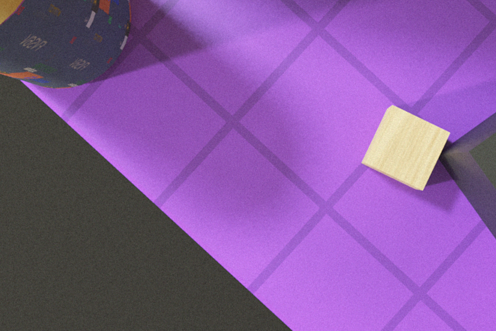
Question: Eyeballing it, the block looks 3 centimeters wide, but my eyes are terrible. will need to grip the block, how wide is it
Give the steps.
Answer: Depth ≈ 35.1 cm
Endpoints: (375, 133), (435, 162)
Apparent span = √((435 − 375)² + (162 − 133)²) = 67 px
Focal length ≈ 1000 px
Actual span = depth × apparent span / focal length = 35.1 × 67 / 1000 = 2.4 cm
